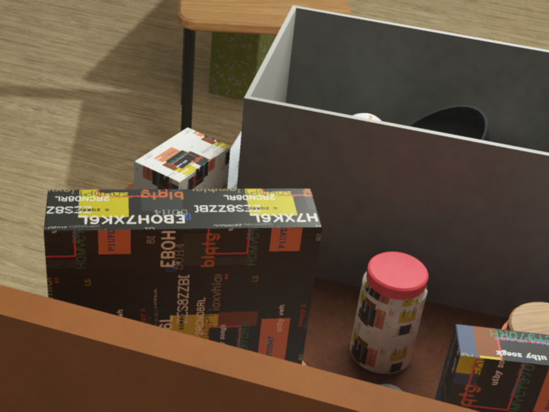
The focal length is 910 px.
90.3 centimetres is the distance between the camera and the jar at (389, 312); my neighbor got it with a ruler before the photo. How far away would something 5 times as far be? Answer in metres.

4.515

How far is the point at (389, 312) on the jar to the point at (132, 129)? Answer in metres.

1.854

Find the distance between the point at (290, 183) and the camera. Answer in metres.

1.011

